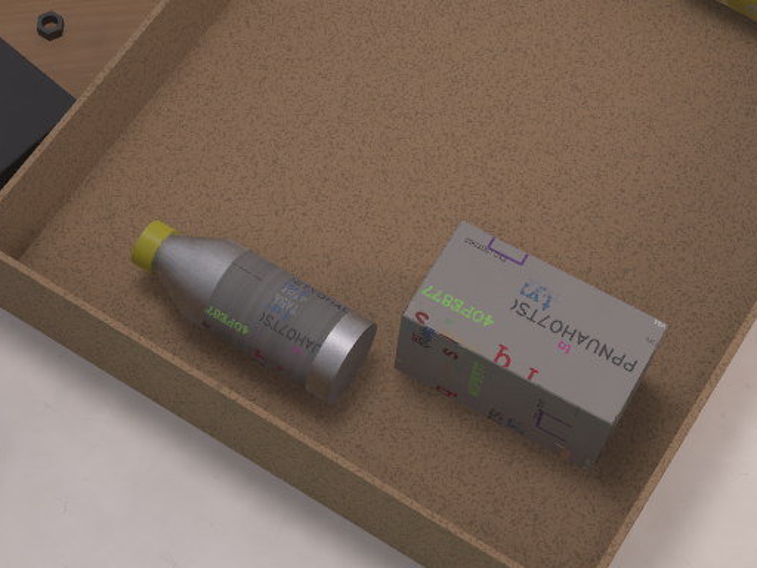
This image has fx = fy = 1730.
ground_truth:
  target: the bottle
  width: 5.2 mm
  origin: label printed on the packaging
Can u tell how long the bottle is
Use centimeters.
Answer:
15 cm
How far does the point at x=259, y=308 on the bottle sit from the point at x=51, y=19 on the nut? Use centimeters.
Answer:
27.8 cm
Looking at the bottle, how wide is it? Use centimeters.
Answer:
That 5.2 mm doesn't fit this picture. I'd estimate 5.2 cm.
